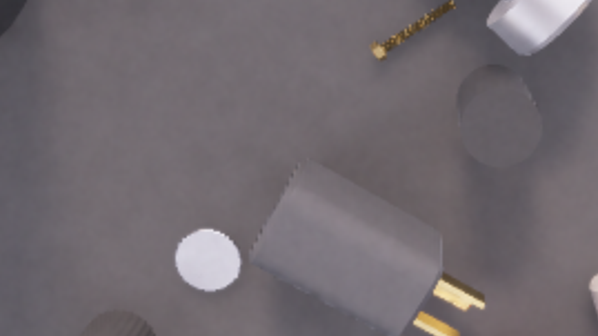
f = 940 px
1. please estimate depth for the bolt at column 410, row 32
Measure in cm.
~24.3 cm.
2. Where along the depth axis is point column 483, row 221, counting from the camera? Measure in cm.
~25.9 cm.
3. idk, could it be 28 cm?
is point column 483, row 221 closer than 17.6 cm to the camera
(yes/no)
No.
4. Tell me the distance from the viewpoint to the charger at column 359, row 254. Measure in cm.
~23.1 cm.
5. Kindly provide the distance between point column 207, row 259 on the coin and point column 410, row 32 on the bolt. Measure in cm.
~8.6 cm.
